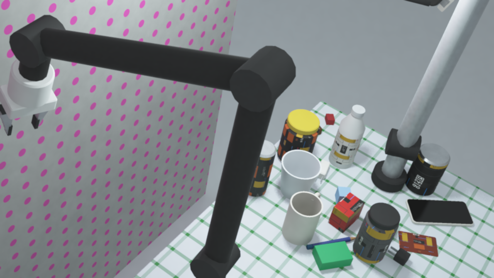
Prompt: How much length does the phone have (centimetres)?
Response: 15 cm

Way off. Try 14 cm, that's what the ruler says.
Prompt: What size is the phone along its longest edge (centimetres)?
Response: 14 cm

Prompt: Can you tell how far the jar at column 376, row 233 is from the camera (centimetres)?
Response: 124 cm

